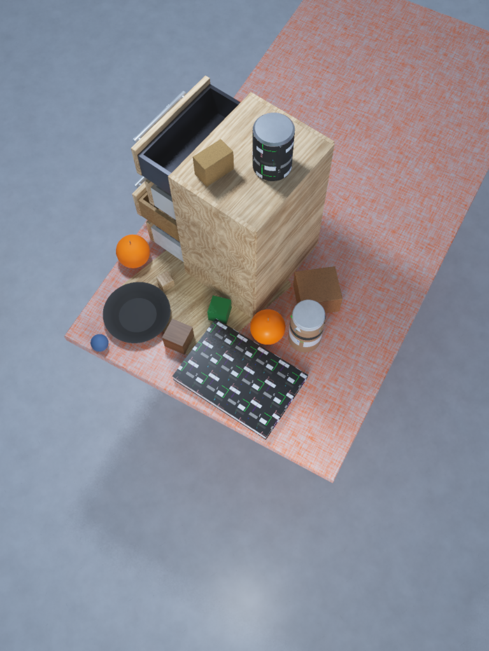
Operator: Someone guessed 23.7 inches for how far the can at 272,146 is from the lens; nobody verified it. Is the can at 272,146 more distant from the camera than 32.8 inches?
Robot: yes
